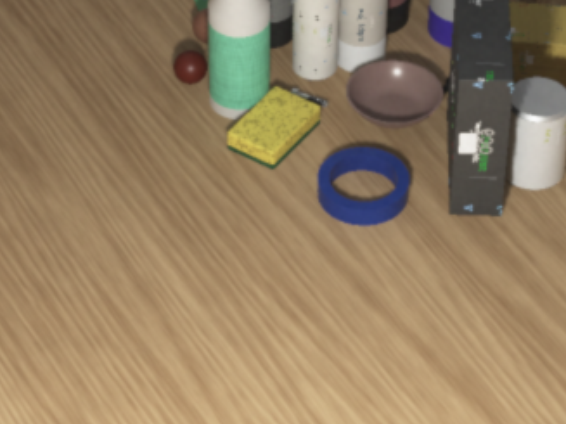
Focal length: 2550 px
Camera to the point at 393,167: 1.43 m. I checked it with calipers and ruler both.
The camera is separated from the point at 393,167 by 1.43 m.
